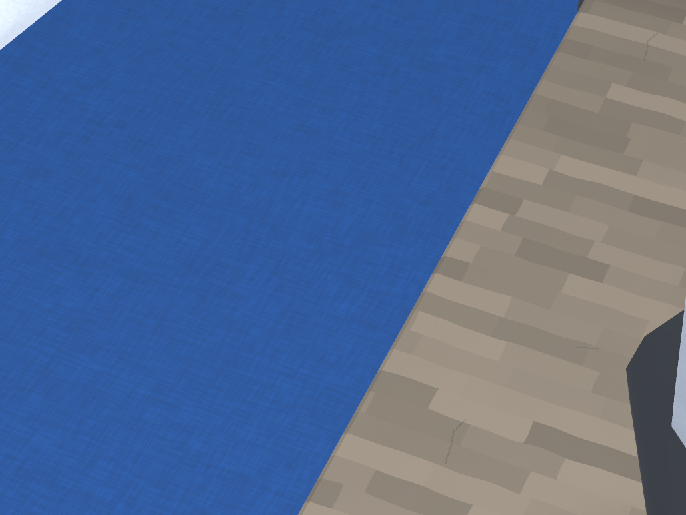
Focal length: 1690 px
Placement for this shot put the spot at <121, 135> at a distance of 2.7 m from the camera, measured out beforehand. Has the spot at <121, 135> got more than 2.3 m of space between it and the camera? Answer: Yes
